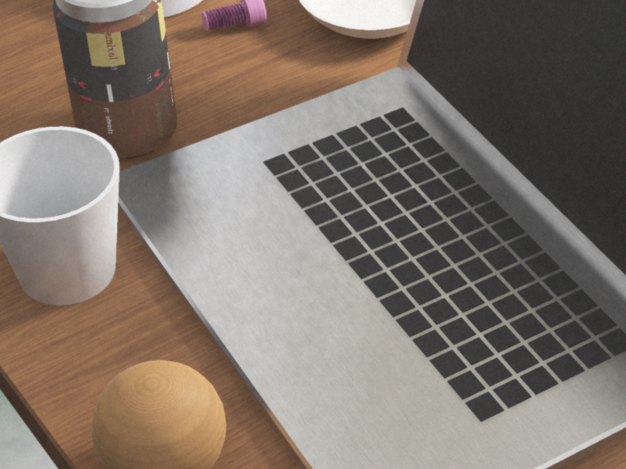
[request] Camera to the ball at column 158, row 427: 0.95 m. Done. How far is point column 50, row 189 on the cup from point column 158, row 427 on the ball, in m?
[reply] Straight line: 0.28 m.
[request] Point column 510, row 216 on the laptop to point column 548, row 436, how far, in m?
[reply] It comes to 0.22 m.
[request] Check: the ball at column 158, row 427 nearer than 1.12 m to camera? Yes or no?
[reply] Yes.
